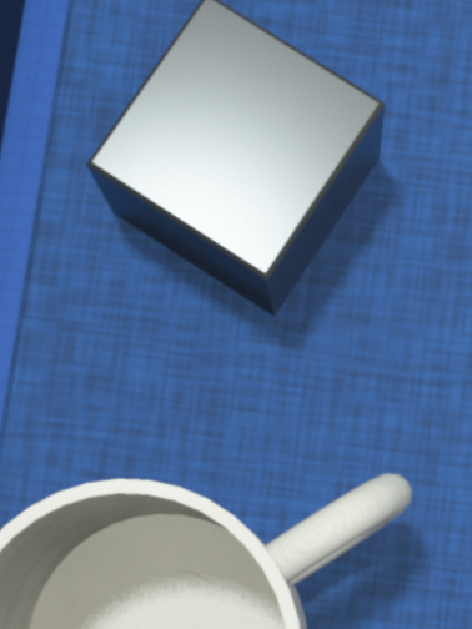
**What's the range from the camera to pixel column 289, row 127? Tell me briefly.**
It's roughly 0.41m from the lens.

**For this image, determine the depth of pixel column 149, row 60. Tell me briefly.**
It's roughly 0.47m from the lens.

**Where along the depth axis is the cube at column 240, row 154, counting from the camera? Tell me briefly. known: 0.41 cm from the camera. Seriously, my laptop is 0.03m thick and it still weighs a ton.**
It looks closer to 0.41m, so I'd double-check that 0.41 cm.

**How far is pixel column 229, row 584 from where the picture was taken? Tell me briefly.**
Roughly 0.44m from the viewpoint.

